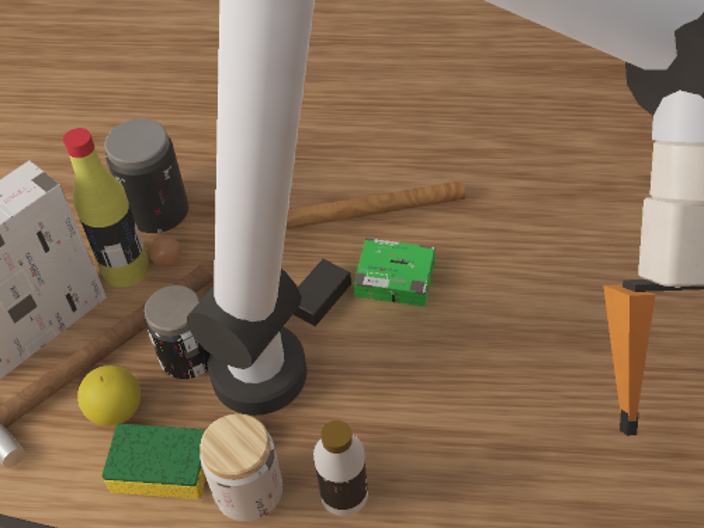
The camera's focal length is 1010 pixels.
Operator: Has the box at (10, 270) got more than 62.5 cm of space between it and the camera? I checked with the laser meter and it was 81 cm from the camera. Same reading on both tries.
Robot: Yep.
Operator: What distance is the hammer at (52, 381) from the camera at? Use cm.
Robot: About 84.4 cm.
